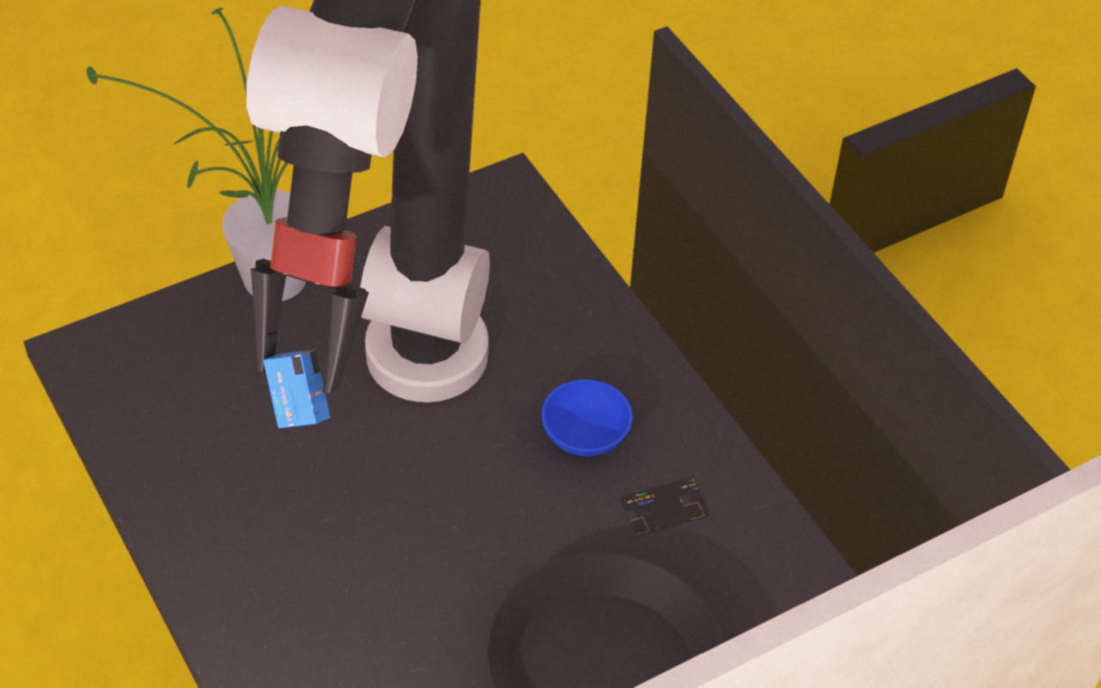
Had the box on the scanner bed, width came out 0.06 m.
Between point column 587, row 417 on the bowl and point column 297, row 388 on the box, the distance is 0.65 m.
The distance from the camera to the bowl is 2.69 m.
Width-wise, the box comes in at 0.06 m.
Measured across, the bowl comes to 0.12 m.
